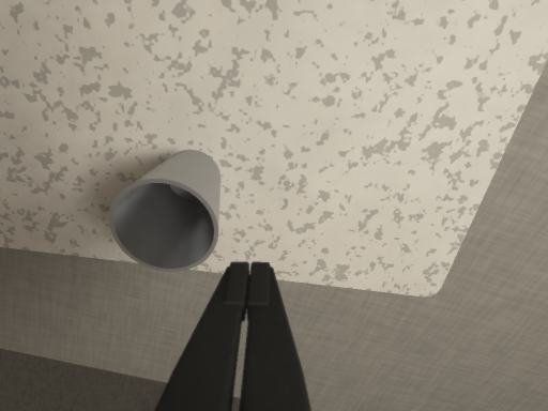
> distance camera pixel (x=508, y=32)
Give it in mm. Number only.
268
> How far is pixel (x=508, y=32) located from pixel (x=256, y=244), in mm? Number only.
278
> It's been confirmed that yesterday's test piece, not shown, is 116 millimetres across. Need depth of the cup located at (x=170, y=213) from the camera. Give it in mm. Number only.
302
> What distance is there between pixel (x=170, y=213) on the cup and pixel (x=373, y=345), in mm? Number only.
292
